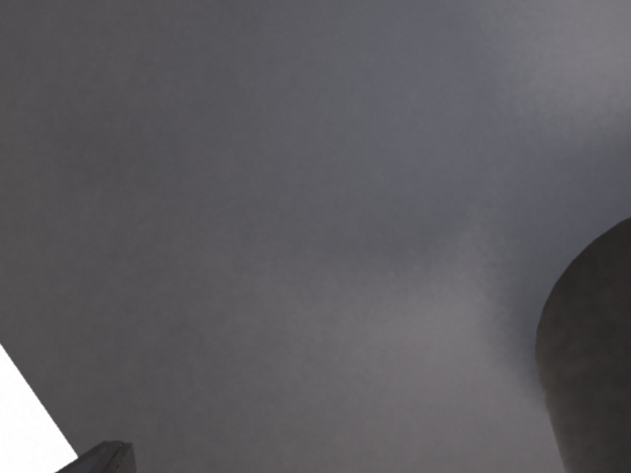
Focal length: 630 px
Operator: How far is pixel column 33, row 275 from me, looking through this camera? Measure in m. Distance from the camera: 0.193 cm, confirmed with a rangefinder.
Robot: About 0.193 m, going by the photo. Is 0.193 cm a typo?
